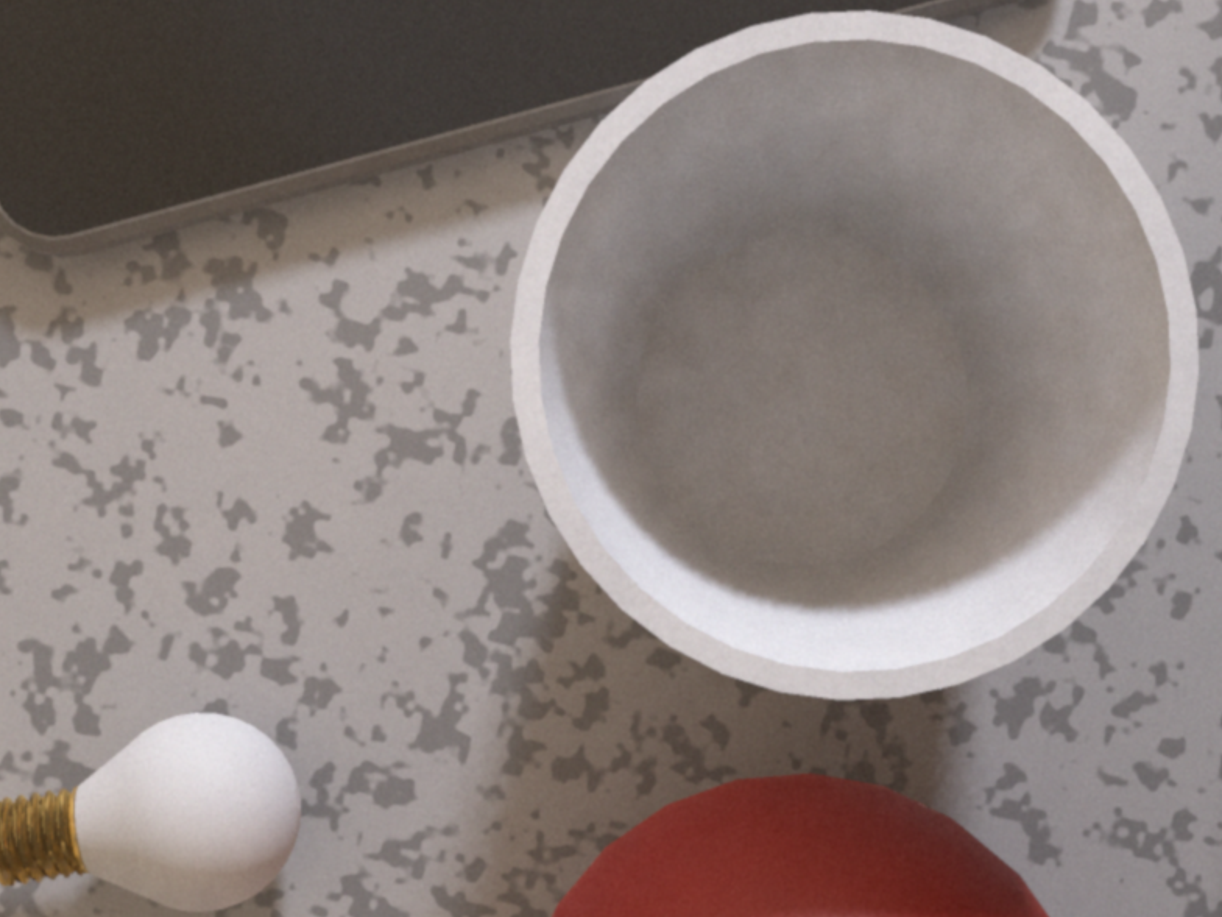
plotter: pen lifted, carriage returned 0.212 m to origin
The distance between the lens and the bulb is 0.302 m.
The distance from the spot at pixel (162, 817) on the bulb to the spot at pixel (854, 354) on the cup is 0.111 m.
